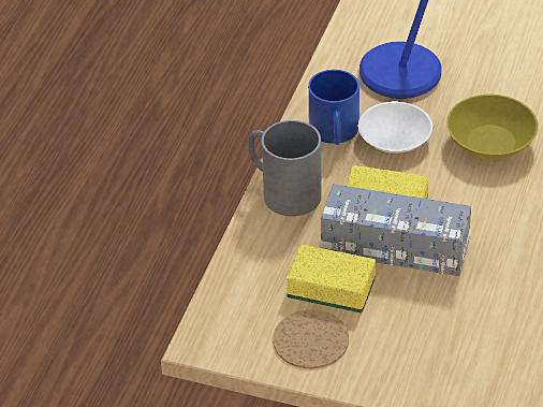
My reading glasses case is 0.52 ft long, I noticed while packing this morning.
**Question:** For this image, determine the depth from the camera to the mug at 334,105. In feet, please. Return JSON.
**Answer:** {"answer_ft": 8.4}

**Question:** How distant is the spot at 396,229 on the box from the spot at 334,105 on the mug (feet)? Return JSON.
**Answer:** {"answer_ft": 0.9}

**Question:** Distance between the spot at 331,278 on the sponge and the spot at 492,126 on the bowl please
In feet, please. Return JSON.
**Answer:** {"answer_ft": 1.4}

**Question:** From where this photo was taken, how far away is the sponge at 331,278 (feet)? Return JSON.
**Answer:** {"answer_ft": 7.7}

